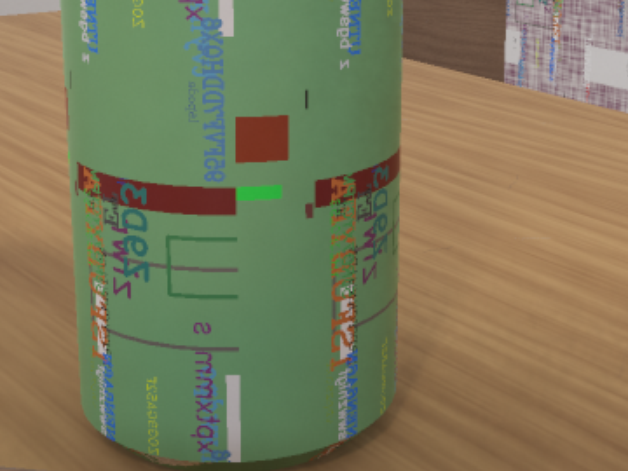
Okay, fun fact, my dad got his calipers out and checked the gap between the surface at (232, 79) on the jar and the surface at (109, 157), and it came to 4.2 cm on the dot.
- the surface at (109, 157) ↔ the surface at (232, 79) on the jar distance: 4.2 cm.
